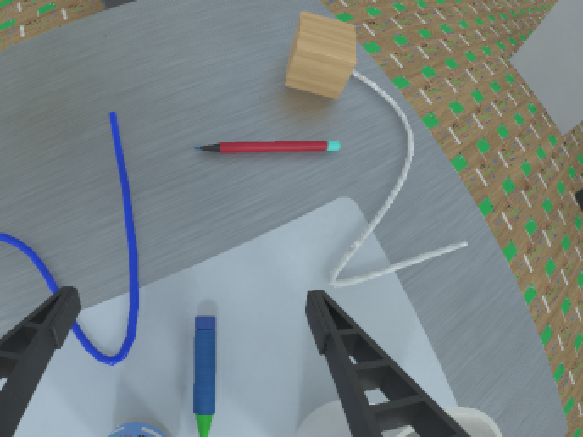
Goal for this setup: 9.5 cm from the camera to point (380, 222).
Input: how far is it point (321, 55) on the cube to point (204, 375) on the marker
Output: roughly 24 cm
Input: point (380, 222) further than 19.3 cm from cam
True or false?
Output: True
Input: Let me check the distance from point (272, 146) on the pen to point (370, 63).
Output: Looks like 15.5 cm.
